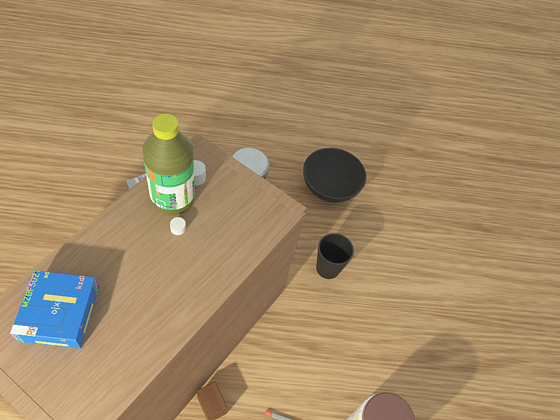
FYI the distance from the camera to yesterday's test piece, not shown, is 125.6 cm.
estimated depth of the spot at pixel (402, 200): 113 cm
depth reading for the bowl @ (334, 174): 114.2 cm
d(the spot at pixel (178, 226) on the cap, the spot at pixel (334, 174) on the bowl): 51.9 cm
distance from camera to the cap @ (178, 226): 70.4 cm
